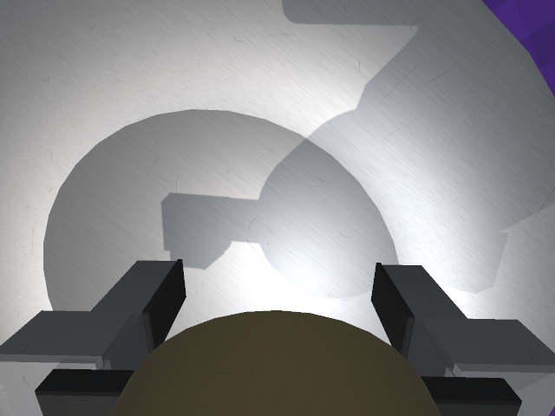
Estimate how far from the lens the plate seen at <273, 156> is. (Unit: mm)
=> Around 107 mm.
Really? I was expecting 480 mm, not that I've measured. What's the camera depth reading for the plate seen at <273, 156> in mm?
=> Around 107 mm.
